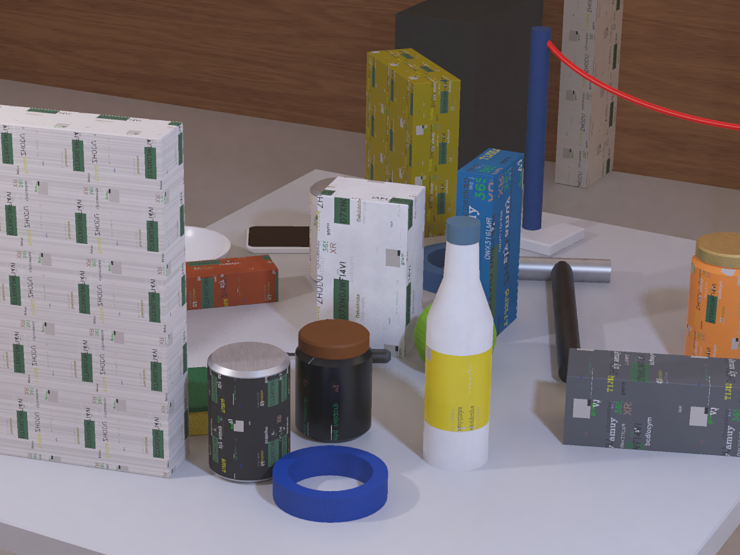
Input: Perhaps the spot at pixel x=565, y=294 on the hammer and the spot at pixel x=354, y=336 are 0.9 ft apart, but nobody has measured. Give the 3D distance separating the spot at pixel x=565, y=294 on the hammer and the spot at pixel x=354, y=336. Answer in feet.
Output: ~1.3 ft
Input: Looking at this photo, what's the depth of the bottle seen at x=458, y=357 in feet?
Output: ~5.7 ft
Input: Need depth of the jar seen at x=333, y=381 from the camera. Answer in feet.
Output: ~5.9 ft
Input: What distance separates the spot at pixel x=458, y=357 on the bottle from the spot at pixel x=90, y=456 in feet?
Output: ~1.1 ft
